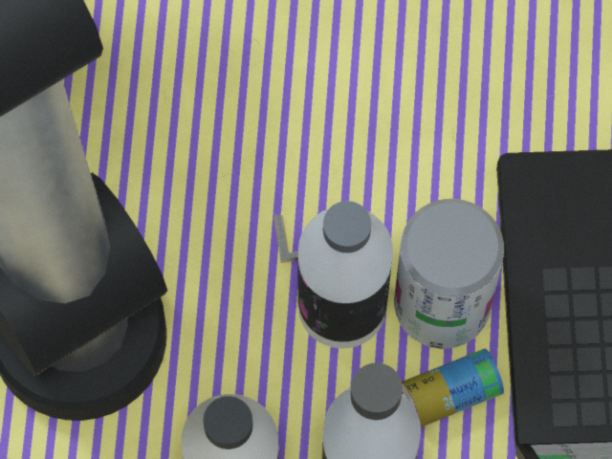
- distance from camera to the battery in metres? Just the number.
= 1.73
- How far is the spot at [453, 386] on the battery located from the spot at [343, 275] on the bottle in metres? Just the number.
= 0.13
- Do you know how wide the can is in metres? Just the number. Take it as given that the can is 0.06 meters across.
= 0.06
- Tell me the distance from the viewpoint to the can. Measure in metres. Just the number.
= 1.55
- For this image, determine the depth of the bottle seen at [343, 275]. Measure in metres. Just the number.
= 1.54
